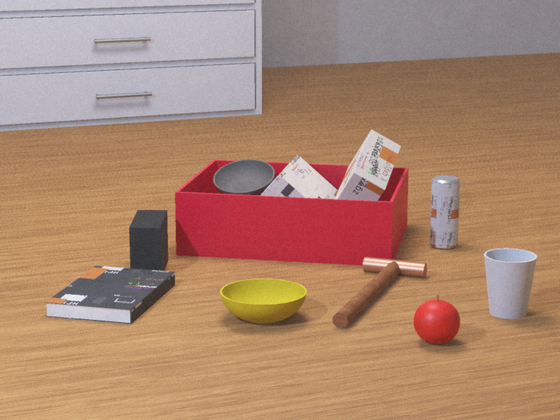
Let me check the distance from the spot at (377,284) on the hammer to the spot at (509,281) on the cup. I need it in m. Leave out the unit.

0.23

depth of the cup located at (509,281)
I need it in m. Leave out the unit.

2.05

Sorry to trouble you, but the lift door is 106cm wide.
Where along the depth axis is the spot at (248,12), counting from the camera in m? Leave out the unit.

3.82

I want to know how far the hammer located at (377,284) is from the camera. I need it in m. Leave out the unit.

2.17

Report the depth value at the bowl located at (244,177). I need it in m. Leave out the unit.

2.59

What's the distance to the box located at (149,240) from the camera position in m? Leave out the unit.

2.25

